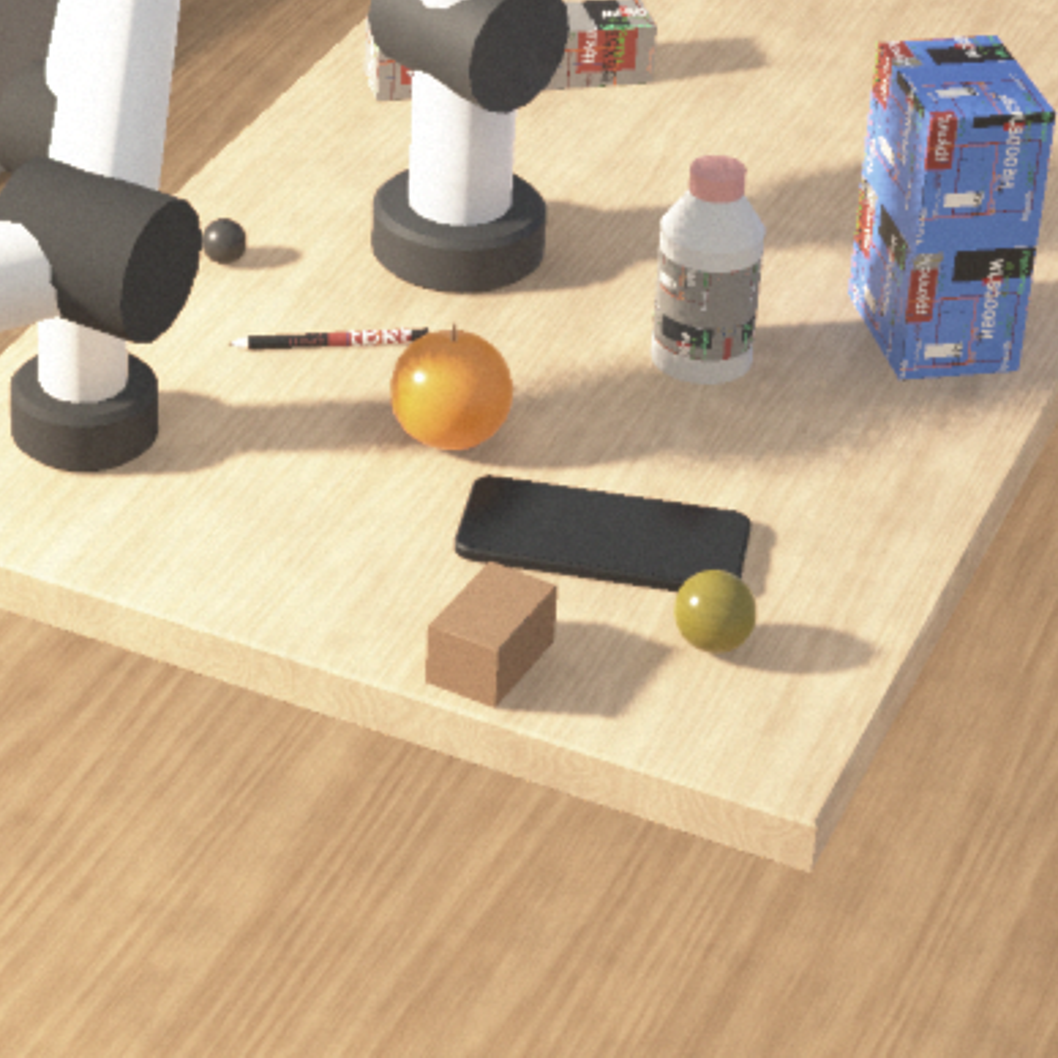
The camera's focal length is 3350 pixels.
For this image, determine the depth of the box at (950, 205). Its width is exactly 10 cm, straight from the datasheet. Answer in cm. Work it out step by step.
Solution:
Actual size ≈ 10.0 cm (as stated)
Opposite edges: (859, 197), (1041, 218)
Size in pixels = √((1041 - 859)² + (218 - 197)²) = 183 px
Distance from the camera = focal length · actual size / size in pixels = 3350 · 10.0 / 183 = 183.1 cm
